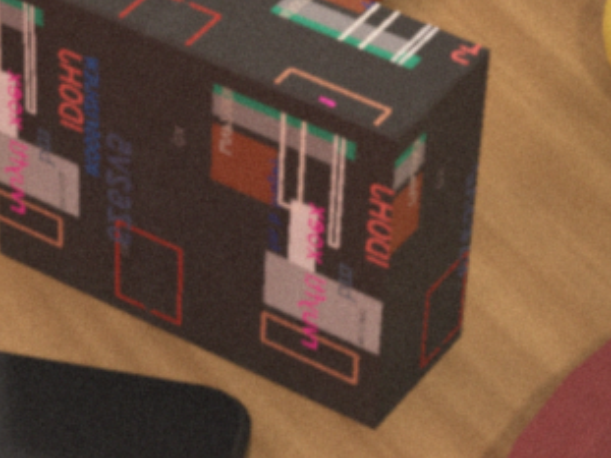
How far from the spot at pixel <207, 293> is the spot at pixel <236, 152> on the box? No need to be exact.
Approx. 3 cm

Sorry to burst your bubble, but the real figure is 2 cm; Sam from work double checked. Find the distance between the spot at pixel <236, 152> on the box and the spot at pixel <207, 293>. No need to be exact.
2 cm

